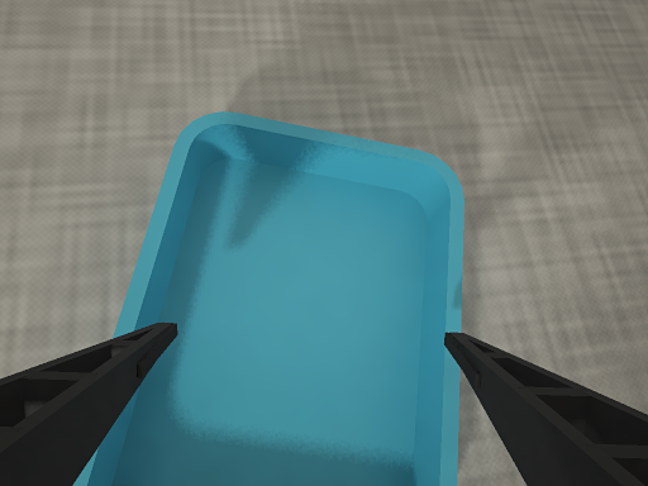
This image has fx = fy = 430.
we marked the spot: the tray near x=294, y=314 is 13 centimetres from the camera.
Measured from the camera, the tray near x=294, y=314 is 13 centimetres away.
